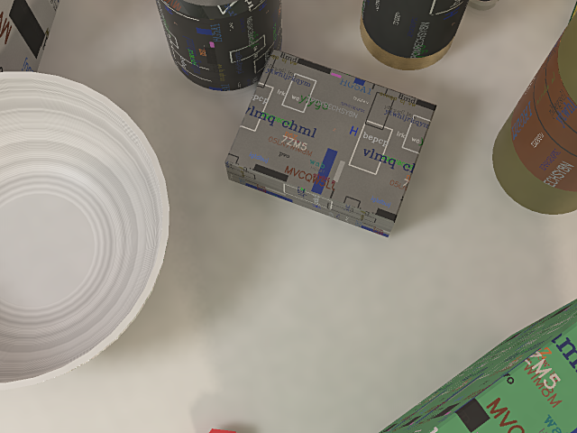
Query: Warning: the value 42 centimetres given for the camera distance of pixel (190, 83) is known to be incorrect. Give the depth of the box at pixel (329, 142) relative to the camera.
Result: Close to 42.5 centimetres.
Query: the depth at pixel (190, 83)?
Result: I'd estimate 46.5 centimetres.
